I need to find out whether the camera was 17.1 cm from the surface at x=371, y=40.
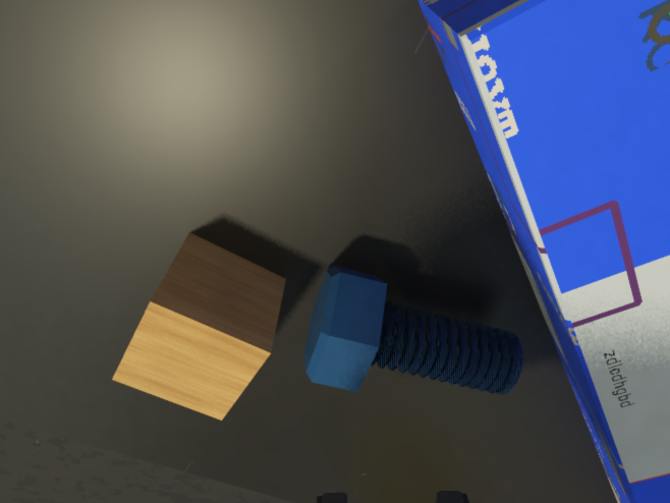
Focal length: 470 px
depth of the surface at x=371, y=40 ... 11 cm
